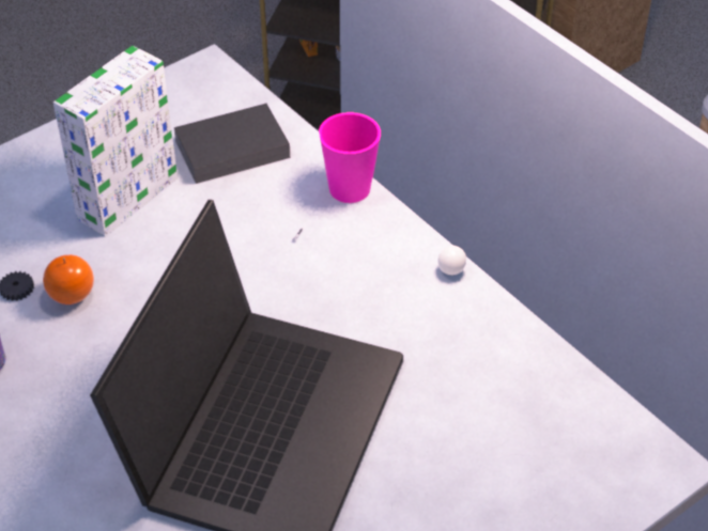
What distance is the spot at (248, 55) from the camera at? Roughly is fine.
3.7 m
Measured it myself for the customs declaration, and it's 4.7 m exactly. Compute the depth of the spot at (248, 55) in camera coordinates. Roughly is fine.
4.7 m
